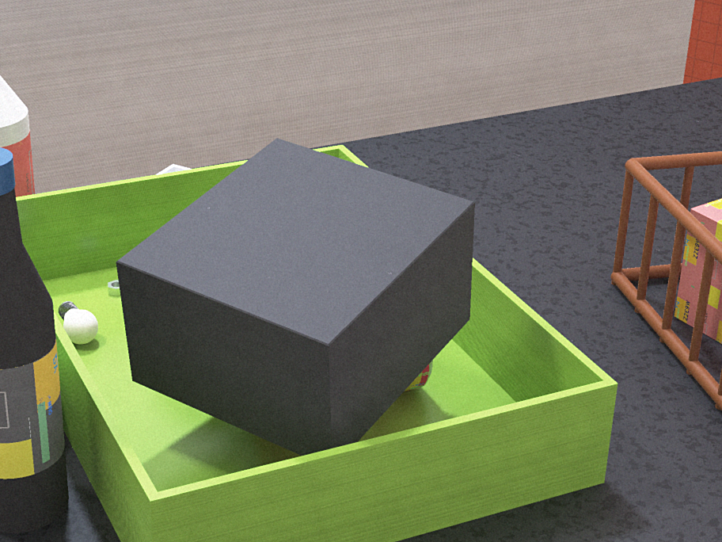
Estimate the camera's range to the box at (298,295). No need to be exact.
83 centimetres.
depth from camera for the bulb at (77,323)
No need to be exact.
103 centimetres.
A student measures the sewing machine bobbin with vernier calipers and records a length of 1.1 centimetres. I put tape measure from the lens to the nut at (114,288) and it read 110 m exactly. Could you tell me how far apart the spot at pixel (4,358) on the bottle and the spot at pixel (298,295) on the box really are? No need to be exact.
17 centimetres.
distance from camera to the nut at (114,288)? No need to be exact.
It looks closer to 110 centimetres, so I'd double-check that 110 m.
